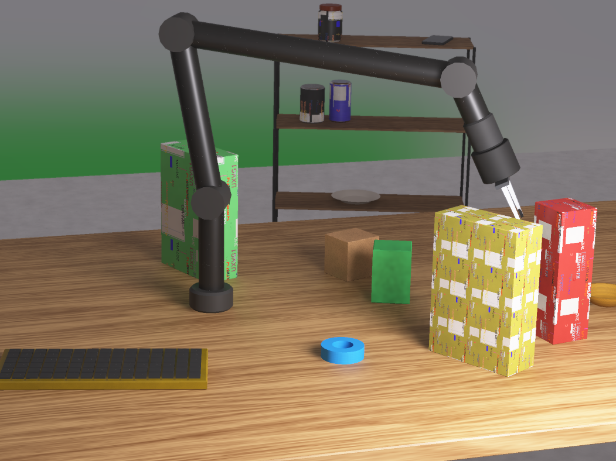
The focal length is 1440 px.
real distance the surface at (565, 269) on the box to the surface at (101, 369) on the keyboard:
72 cm
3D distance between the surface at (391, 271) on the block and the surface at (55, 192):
429 cm
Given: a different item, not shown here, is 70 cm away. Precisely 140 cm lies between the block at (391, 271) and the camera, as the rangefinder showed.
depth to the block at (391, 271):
140 cm
